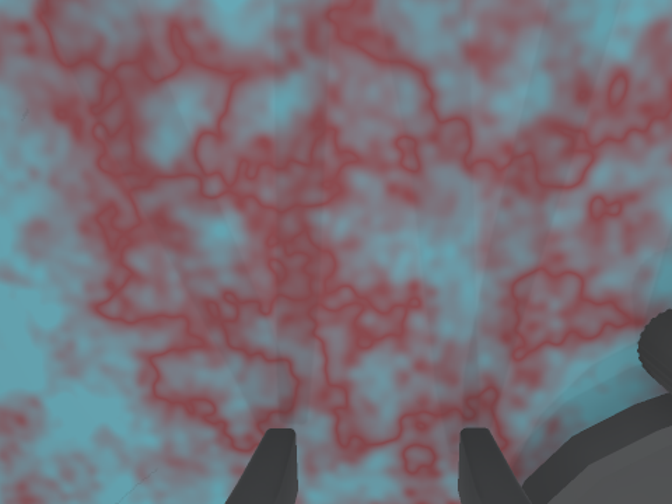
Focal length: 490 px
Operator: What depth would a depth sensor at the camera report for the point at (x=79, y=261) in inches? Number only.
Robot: 5
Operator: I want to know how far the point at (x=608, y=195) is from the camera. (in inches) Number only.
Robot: 4.3
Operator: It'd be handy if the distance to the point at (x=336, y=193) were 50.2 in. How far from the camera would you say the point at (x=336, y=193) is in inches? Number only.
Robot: 4.6
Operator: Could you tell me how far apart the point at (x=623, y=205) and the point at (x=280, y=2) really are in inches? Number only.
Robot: 3.6
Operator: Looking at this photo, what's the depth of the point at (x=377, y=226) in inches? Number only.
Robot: 4.6
